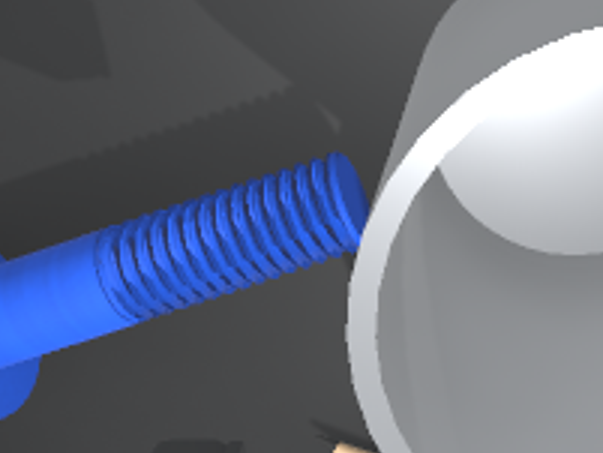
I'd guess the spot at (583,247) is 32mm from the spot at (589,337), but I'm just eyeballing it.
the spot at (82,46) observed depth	193mm.
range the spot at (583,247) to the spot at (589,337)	37mm.
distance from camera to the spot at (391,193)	89mm.
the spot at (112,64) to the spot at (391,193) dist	117mm.
